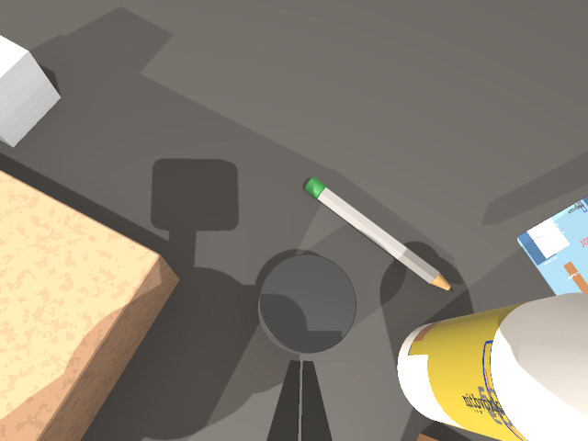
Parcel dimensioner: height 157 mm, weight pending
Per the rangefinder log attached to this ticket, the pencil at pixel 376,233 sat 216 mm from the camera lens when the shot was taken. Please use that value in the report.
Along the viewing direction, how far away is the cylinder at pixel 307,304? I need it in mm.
188
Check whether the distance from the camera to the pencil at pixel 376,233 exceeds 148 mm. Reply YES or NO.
YES
